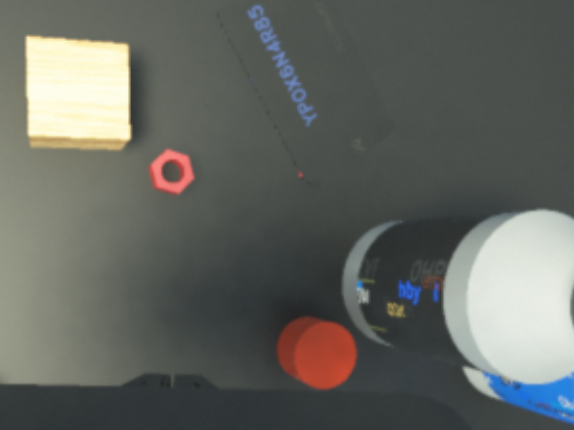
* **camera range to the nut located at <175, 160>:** 27 cm
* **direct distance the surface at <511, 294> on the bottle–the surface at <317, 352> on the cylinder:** 9.3 cm
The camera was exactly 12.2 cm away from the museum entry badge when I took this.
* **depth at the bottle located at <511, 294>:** 20.9 cm
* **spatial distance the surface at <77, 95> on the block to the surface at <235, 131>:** 7.5 cm
